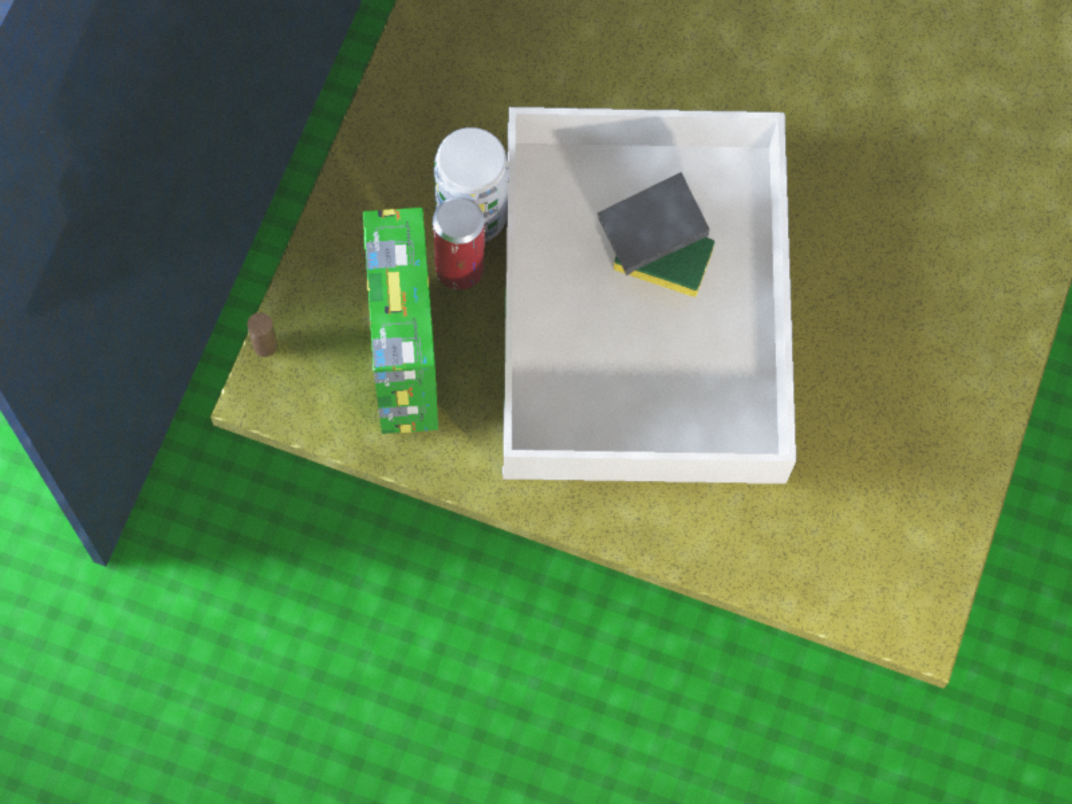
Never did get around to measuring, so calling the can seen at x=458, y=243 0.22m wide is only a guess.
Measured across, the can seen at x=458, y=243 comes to 0.05m.
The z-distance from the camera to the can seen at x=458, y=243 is 2.27m.
